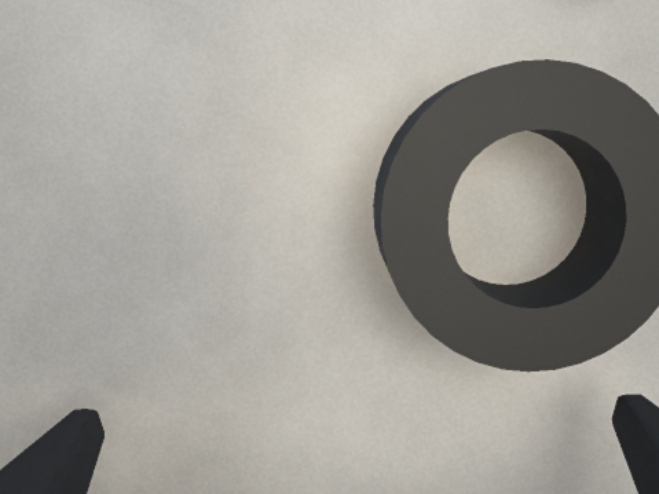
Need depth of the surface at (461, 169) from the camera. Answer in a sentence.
Relative to the camera, the surface at (461, 169) sits at a depth of 11.9 centimeters.
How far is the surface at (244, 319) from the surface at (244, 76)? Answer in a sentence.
In the real scene, the surface at (244, 319) and the surface at (244, 76) are separated by 4.9 centimeters, point to point.
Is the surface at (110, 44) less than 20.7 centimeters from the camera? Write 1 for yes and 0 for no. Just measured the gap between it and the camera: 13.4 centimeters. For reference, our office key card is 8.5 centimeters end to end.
1.
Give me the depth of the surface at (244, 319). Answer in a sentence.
The depth of the surface at (244, 319) is 14.4 centimeters.
